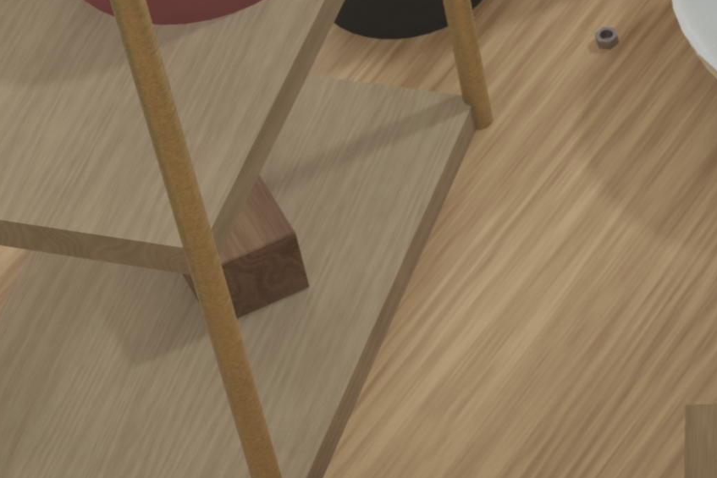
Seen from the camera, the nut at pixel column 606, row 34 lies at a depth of 1.58 meters.
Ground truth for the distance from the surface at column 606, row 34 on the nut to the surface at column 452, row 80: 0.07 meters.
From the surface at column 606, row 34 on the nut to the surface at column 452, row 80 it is 0.07 meters.
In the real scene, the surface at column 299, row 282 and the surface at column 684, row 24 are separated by 0.19 meters, point to point.
